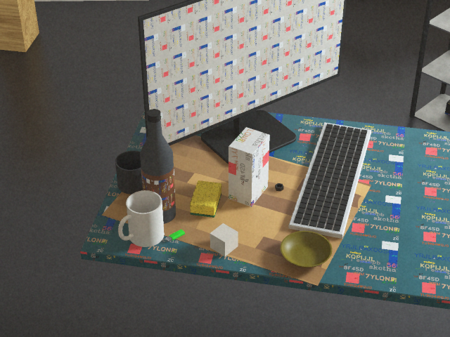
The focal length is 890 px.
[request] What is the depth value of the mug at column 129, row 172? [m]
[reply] 2.19
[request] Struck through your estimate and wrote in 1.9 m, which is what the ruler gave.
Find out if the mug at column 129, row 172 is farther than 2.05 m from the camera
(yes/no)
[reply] No.
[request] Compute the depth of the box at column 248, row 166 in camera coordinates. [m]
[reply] 1.84
